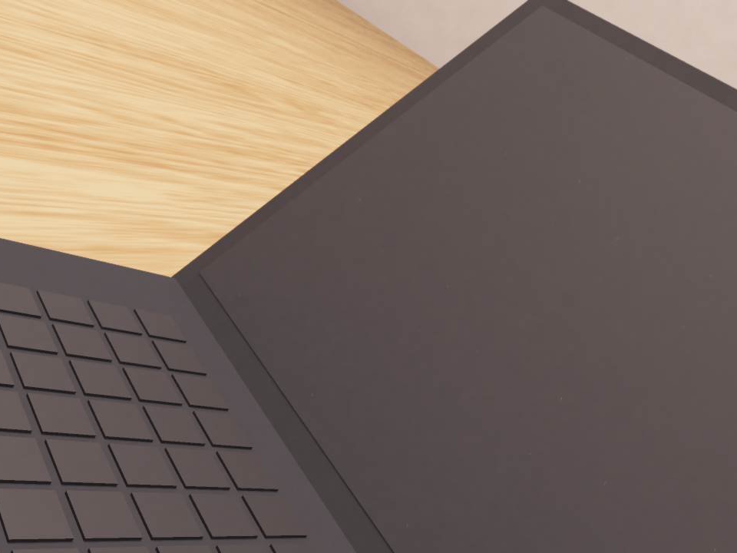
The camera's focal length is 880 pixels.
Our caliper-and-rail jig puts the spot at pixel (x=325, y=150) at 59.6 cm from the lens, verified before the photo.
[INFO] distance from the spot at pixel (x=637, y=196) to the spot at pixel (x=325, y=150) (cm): 39.3
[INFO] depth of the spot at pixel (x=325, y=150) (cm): 59.6
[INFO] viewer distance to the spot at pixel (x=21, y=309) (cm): 20.2
